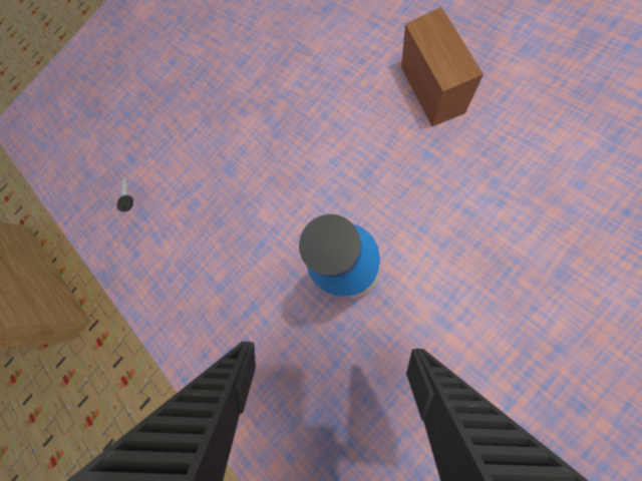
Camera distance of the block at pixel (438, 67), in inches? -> 9.7
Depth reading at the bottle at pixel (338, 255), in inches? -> 4.9
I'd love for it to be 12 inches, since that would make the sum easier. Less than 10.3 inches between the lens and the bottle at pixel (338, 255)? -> yep
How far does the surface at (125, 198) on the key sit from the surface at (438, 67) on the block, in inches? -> 15.7
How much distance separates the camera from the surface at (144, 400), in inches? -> 37.3
